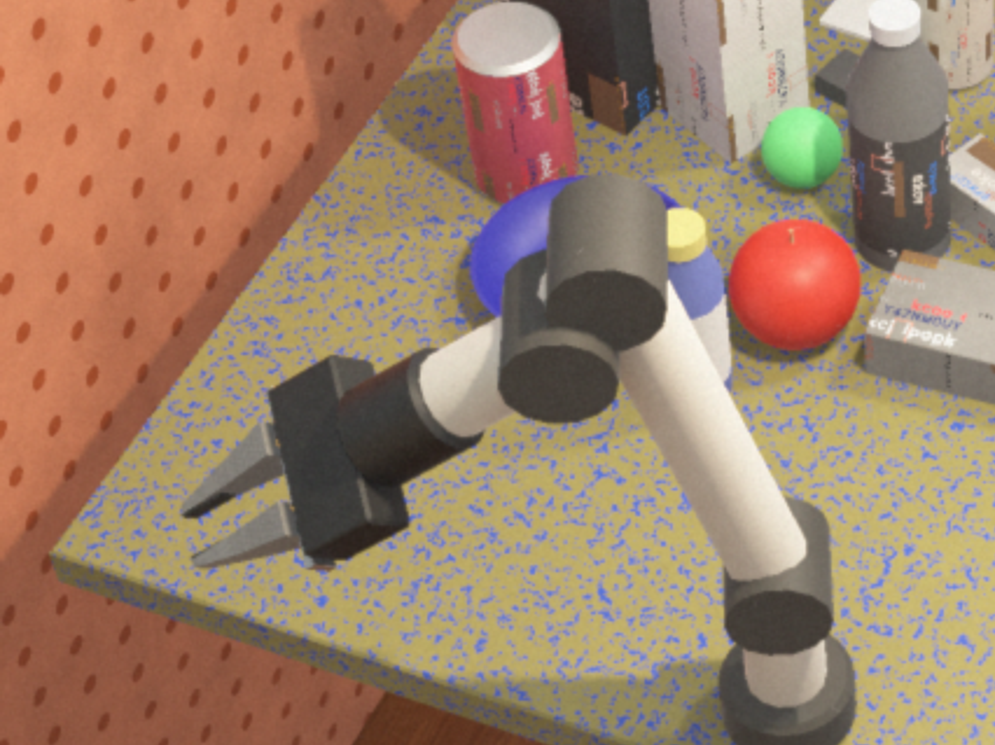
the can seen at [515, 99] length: 0.12 meters.
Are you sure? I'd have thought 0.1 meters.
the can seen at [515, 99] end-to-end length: 0.12 meters.
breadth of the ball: 0.05 meters.
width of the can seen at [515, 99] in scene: 0.06 meters.
